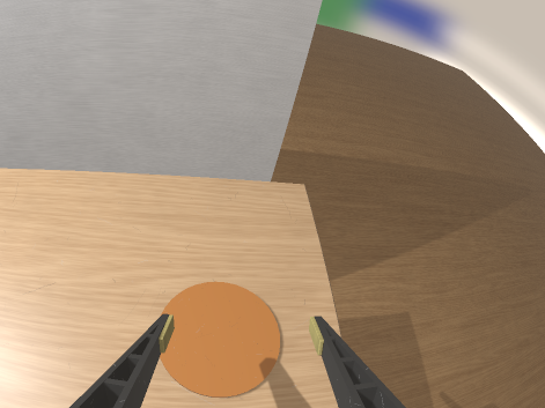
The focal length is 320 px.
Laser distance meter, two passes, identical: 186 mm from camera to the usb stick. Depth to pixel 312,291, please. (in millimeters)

approx. 277 mm

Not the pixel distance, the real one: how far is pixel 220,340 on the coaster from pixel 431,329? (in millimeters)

approx. 1220 mm

